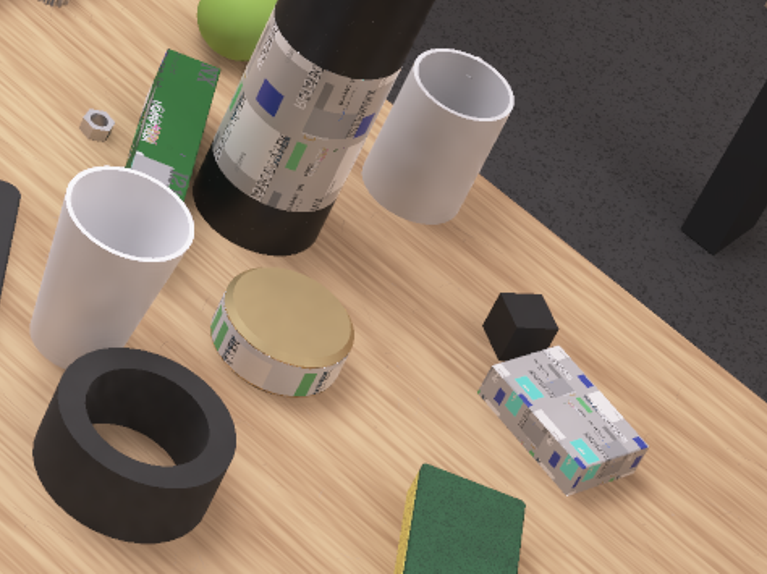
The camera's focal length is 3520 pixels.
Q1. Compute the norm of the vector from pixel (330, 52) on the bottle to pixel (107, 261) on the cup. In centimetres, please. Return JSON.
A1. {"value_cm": 21}

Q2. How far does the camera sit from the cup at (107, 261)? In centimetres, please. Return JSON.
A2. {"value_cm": 205}

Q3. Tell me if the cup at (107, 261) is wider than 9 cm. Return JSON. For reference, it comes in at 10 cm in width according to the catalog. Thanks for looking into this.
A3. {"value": true}

